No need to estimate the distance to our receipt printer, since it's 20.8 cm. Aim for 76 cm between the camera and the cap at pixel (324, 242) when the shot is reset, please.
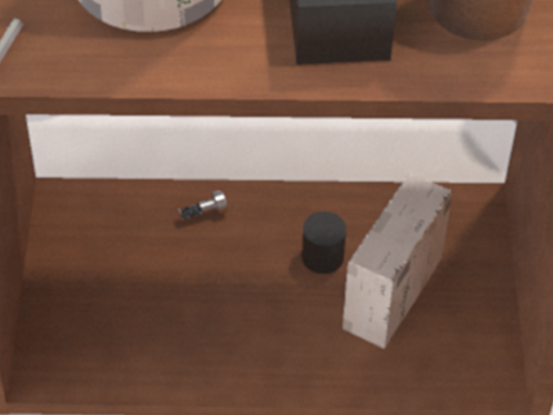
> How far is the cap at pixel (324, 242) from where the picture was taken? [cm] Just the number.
96.5
